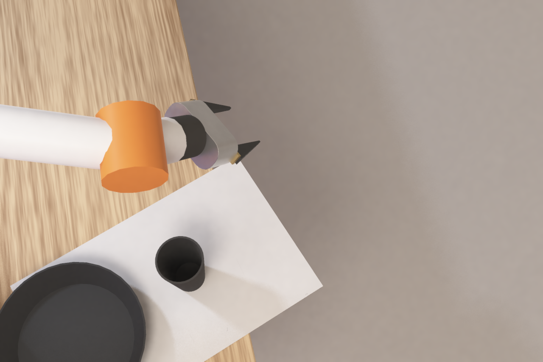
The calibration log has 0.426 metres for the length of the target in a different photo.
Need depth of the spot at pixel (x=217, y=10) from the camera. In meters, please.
Approximately 2.057 metres
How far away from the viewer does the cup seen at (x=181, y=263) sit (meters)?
Approximately 1.044 metres
